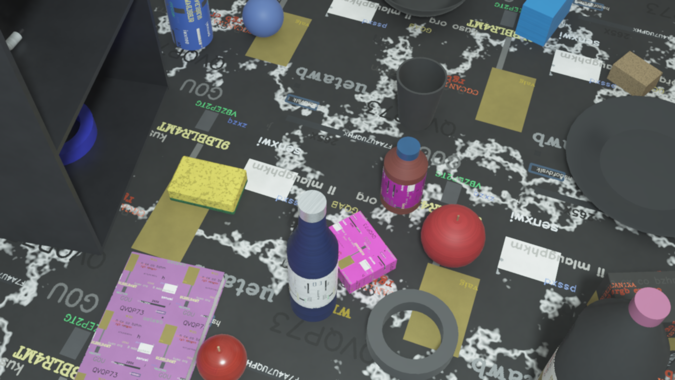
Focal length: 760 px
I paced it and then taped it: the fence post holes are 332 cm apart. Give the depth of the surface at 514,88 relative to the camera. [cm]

about 120 cm

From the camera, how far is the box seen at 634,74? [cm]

about 118 cm

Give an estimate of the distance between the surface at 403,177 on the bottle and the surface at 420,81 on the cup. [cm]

about 21 cm

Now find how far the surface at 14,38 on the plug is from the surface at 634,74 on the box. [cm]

about 89 cm

